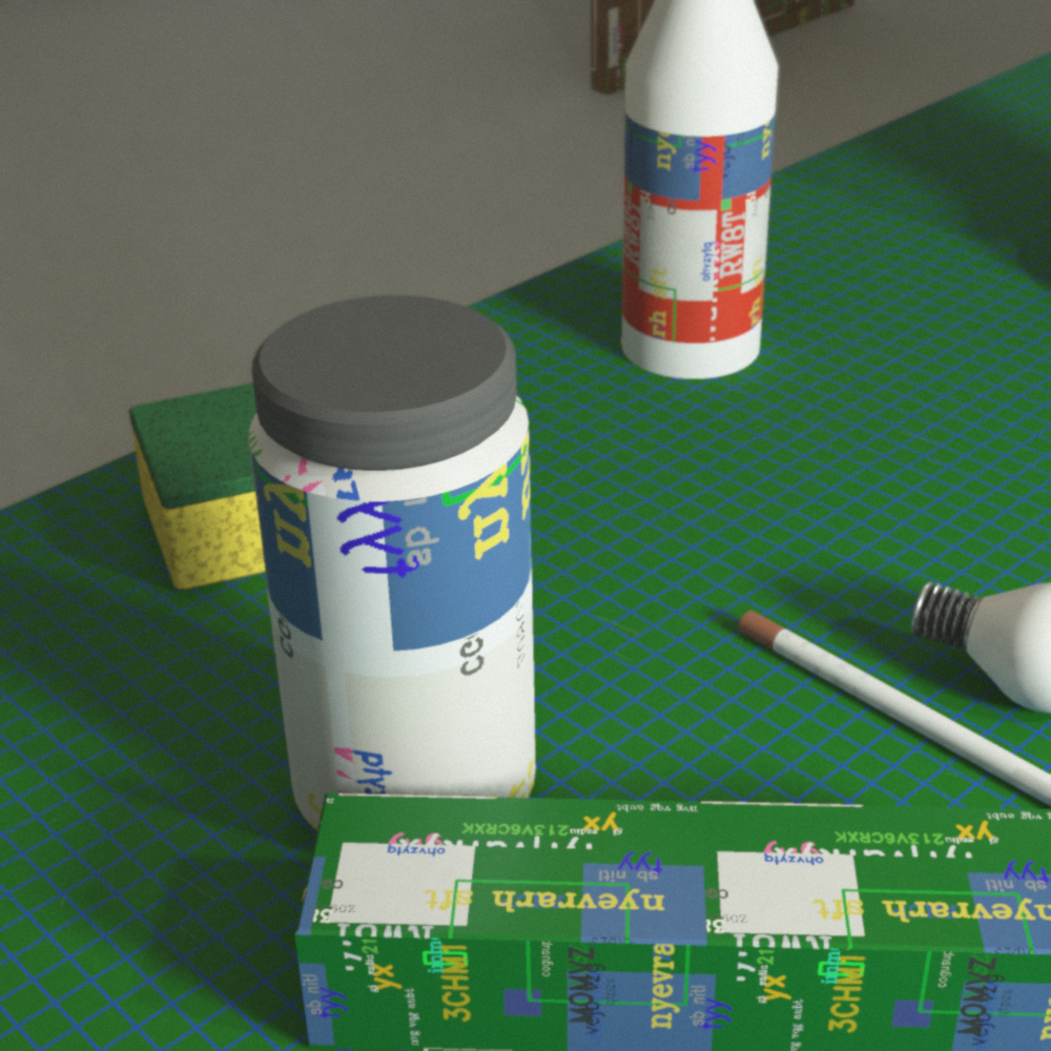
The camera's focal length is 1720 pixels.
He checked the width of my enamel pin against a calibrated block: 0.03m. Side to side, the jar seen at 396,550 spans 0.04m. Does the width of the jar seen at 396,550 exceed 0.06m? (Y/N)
N

